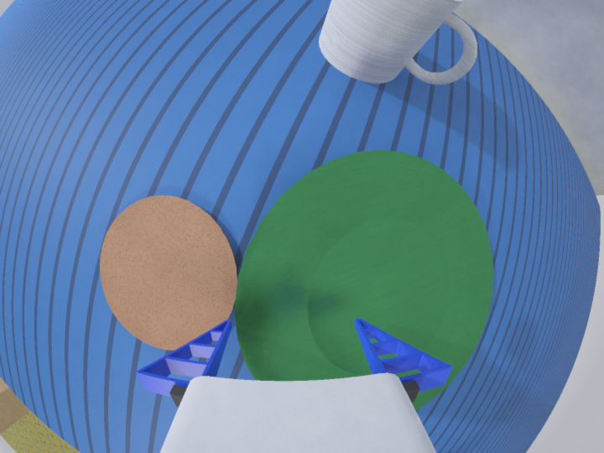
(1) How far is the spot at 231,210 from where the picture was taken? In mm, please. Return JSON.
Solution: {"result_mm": 145}
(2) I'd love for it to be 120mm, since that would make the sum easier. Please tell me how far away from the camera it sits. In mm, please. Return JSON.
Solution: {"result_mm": 145}
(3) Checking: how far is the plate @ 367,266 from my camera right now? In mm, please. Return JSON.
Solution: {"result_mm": 153}
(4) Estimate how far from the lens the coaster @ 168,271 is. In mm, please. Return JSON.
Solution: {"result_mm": 133}
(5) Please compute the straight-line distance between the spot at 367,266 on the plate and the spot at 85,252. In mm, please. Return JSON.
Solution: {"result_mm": 206}
